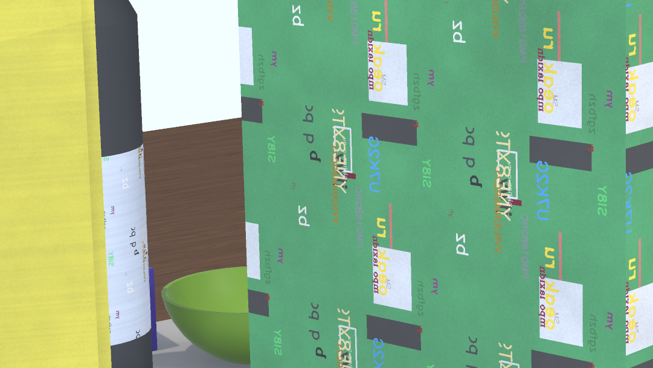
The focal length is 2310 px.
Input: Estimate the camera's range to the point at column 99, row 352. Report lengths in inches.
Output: I'd say 41 in.
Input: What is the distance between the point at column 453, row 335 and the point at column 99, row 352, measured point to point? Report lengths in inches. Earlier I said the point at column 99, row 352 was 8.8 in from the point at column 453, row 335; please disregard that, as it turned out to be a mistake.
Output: That's roughly 8.1 in.
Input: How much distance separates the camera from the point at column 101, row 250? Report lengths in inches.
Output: The point at column 101, row 250 sits about 40.7 in away.
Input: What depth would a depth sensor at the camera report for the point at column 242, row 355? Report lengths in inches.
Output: Somewhere near 57.1 in.
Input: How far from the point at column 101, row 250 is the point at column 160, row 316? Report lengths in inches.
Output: It comes to 134.3 in.
